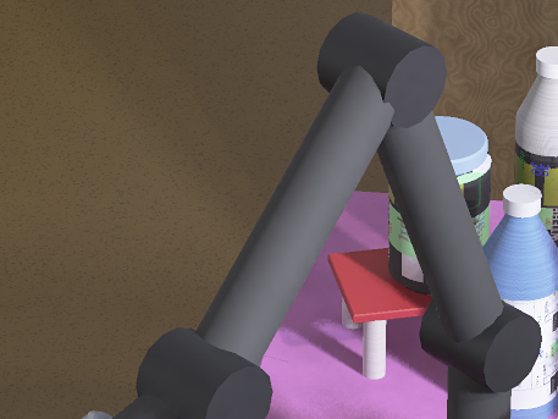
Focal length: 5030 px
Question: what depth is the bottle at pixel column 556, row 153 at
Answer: 13.2ft

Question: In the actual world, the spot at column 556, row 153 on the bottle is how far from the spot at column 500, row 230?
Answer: 0.4ft

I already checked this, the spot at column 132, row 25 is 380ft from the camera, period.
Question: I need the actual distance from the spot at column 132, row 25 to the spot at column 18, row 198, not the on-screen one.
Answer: 1.4ft

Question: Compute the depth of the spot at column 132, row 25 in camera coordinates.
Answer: Roughly 20.4ft. The 380ft figure must have the wrong number or unit.

